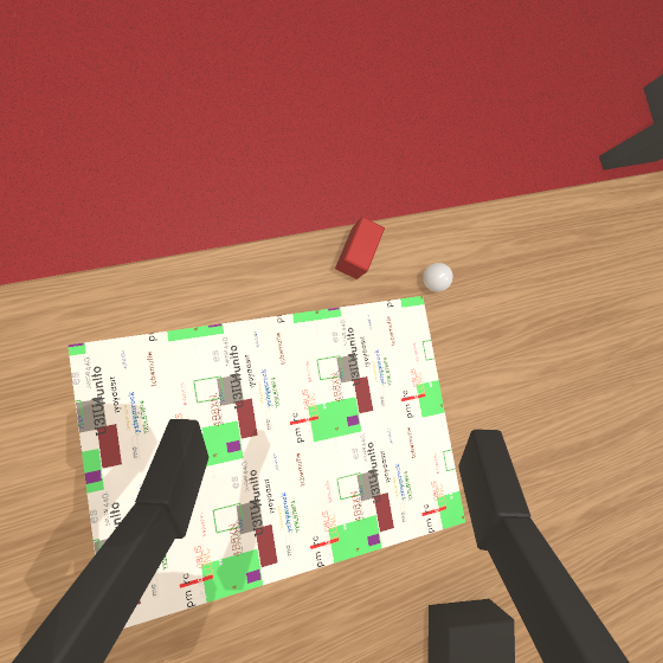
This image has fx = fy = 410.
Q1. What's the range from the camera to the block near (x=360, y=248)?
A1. 34.1 cm.

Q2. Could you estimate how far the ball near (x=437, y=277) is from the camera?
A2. 36.5 cm.

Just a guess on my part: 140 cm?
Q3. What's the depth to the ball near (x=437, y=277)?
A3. 36.5 cm.

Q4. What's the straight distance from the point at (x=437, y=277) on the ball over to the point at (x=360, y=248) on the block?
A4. 7.7 cm.

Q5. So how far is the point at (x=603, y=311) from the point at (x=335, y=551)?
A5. 36.3 cm.

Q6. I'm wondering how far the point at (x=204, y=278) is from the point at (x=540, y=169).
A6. 133.4 cm.

